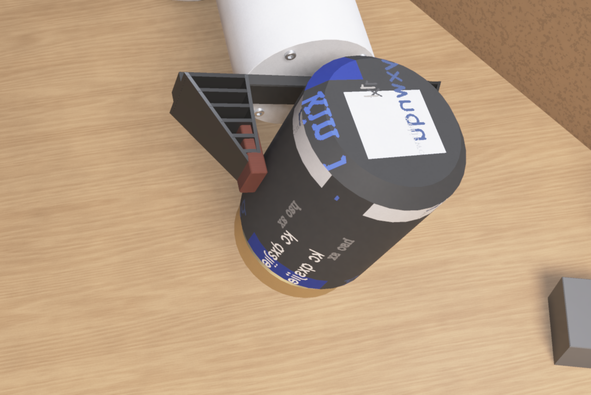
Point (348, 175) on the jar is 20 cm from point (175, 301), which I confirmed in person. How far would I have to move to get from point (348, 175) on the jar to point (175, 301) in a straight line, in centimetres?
Straight line: 20 cm.

